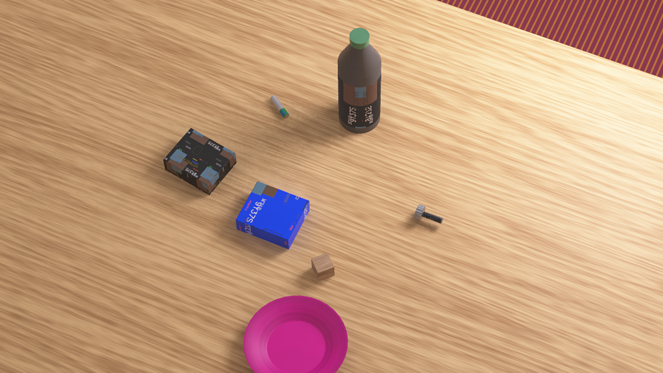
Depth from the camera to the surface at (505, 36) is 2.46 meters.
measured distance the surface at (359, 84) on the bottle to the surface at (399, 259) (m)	0.27
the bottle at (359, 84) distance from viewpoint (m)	2.25
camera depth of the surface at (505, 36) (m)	2.46
